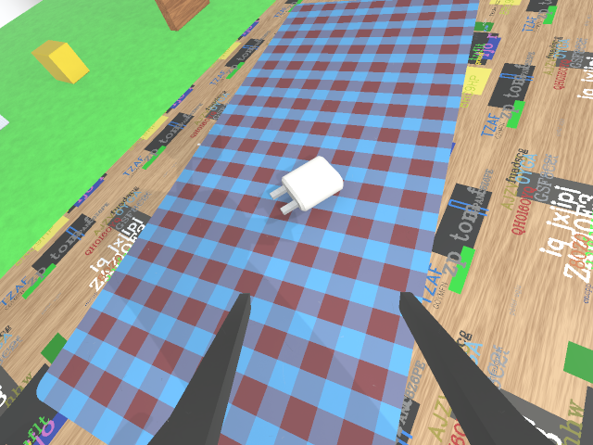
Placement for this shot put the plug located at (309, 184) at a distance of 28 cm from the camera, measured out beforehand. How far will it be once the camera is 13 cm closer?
15 cm
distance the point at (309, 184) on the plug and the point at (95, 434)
24.9 cm
